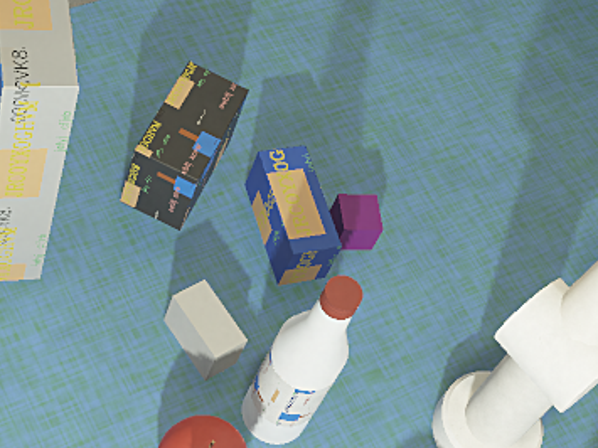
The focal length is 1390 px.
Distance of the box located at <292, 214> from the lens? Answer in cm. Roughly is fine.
130 centimeters.
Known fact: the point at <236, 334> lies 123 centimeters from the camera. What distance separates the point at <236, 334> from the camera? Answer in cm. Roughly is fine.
123 centimeters.
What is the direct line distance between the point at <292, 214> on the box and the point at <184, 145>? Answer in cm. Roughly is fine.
12 centimeters.
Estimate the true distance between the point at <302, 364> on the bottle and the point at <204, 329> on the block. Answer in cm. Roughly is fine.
14 centimeters.
